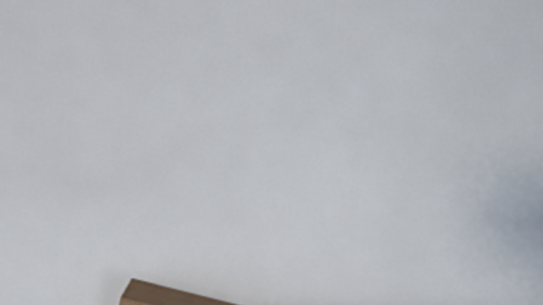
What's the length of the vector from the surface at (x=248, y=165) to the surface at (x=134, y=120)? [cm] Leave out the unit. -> 5
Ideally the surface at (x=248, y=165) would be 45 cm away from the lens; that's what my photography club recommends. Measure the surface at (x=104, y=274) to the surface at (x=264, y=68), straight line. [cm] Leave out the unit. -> 10
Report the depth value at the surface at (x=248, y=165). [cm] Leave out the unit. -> 25
